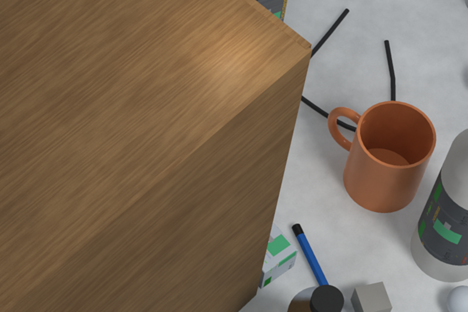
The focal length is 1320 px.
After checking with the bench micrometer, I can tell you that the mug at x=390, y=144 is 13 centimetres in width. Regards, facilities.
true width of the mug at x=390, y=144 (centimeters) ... 13
